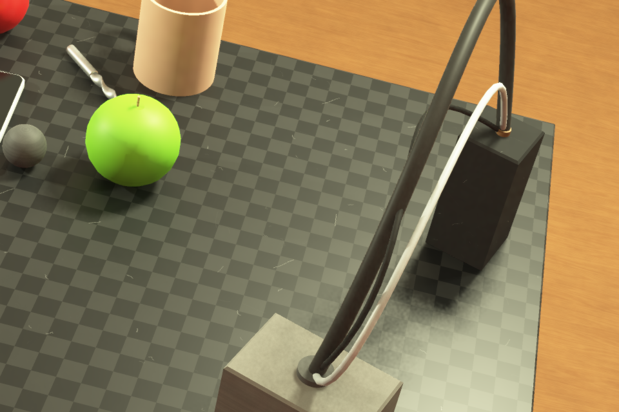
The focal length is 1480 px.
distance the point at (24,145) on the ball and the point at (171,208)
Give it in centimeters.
13.8

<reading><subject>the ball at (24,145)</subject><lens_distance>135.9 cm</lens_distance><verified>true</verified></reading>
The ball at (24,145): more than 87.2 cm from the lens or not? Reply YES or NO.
YES

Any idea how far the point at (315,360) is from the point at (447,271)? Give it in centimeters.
30.5

